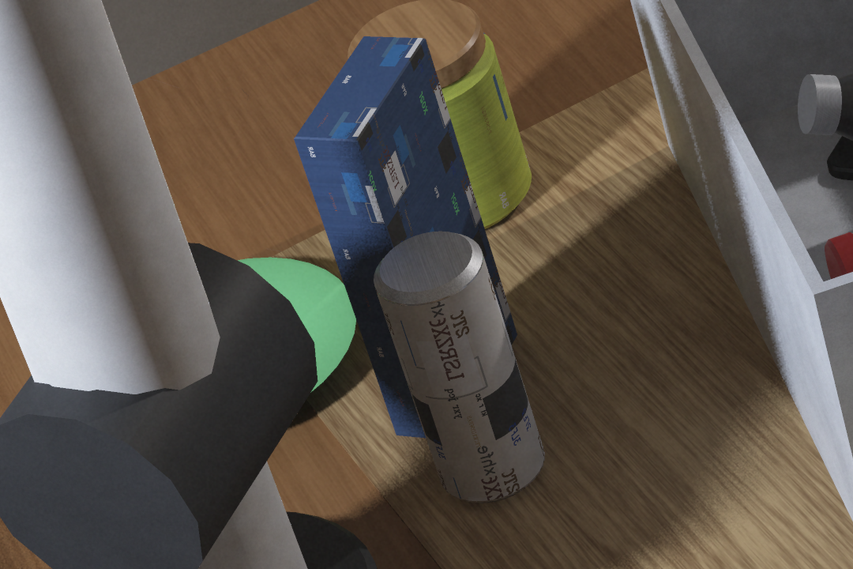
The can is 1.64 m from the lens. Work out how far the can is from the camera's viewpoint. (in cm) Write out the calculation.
Distance ≈ 164.0 cm (as stated)
No estimate is needed, so the answer is 164.0 cm.
